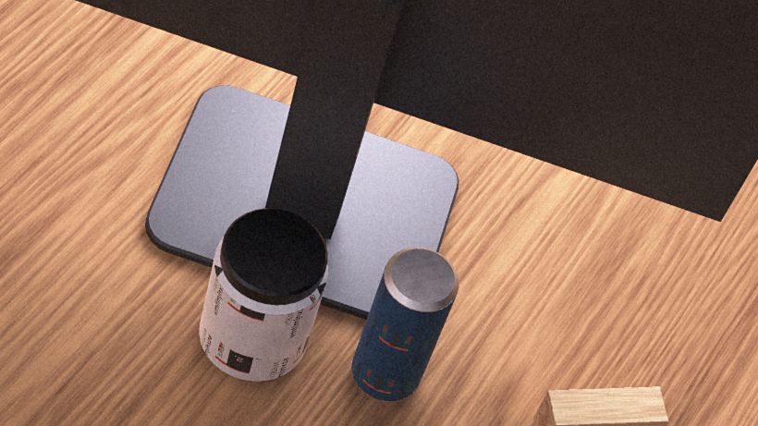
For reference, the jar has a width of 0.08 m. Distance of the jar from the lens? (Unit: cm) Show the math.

Actual size ≈ 8.0 cm, as given
Opposite edges: (209, 281), (318, 308)
Apparent size = √((318 - 209)² + (308 - 281)²) = 112 px
Focal length ≈ 1860 px
Distance from the camera = focal length × actual size / apparent size = 1860 × 8.0 / 112 = 132.9 cm
